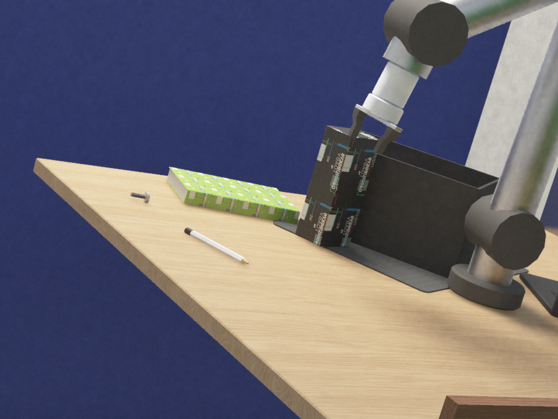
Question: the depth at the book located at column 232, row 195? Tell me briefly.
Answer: 223 cm, roughly.

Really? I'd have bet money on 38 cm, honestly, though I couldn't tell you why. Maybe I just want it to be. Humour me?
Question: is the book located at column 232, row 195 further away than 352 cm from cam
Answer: No

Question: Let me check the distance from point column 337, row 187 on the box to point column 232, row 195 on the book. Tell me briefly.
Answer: About 21 cm.

